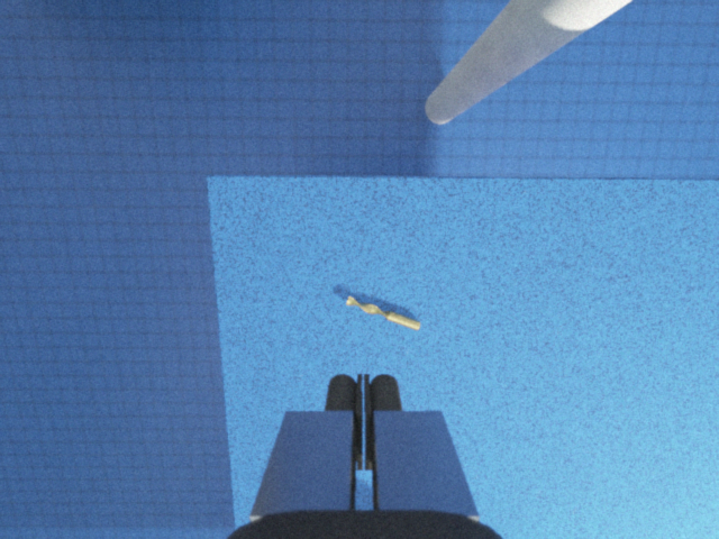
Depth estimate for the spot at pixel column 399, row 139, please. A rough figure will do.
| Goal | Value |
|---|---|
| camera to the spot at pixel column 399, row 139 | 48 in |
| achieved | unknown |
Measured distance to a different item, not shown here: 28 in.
Close to 43 in.
